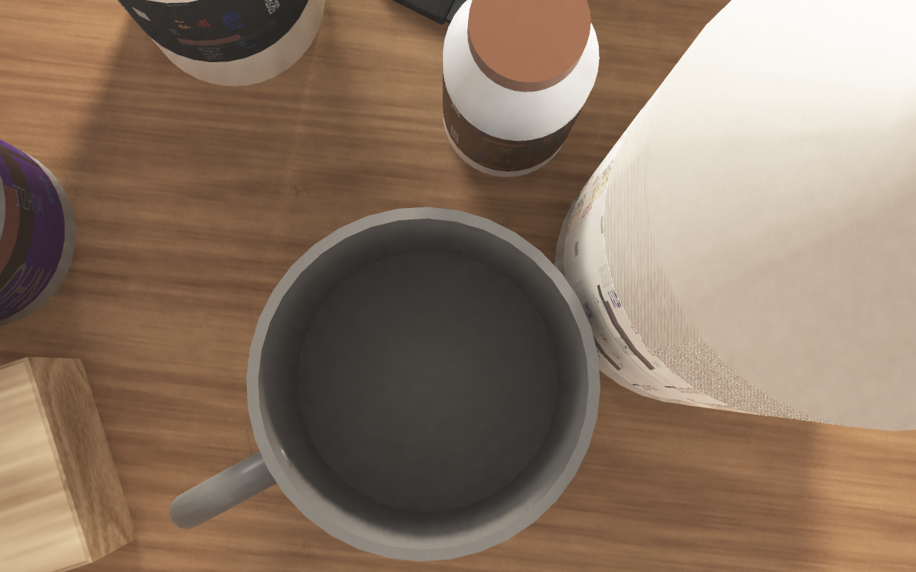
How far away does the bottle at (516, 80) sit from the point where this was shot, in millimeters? 375 mm
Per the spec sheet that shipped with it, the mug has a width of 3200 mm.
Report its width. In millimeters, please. I think there's been a mix-up: it looks like 89 mm, not 3200 mm.
